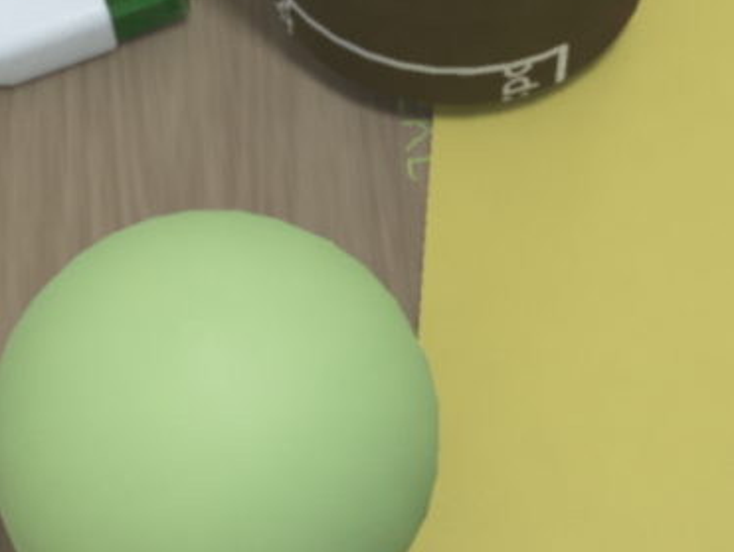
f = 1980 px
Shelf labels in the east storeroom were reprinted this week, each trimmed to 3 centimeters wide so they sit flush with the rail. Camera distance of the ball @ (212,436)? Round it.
around 26 centimeters
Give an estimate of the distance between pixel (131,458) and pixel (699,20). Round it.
around 16 centimeters
